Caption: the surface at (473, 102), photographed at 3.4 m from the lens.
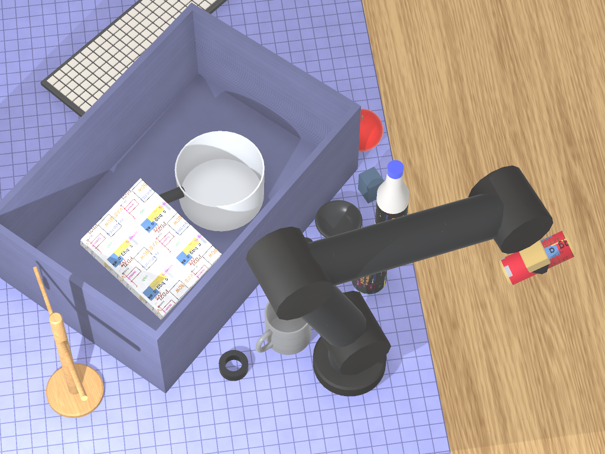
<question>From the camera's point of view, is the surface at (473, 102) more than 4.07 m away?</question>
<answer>no</answer>
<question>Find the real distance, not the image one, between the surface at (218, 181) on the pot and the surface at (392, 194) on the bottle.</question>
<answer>0.29 m</answer>
